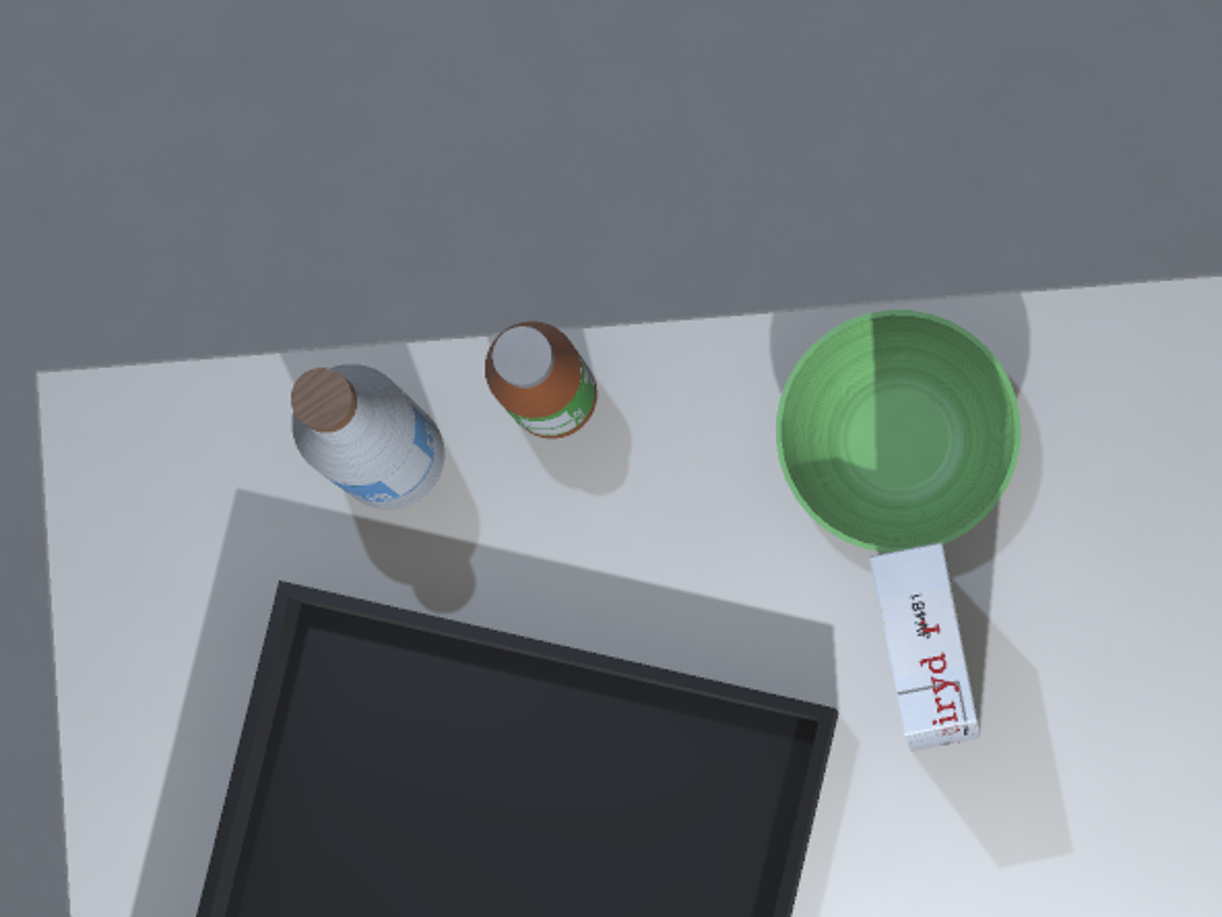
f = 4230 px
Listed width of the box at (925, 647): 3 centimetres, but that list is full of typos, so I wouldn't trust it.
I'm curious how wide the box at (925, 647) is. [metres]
approx. 0.04 meters

